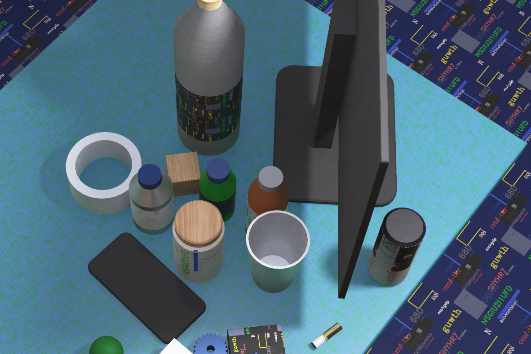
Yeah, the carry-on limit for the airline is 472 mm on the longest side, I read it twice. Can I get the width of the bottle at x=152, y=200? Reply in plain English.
Just about 55 mm.
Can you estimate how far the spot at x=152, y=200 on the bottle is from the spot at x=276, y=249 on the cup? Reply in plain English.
It's about 180 mm.
